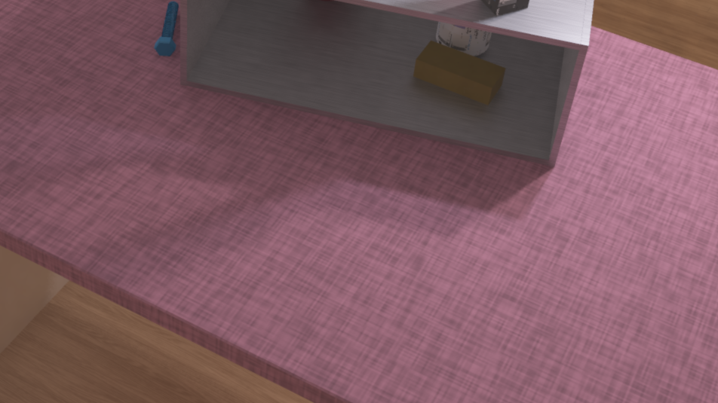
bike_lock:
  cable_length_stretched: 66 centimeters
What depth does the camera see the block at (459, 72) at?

approx. 155 centimeters

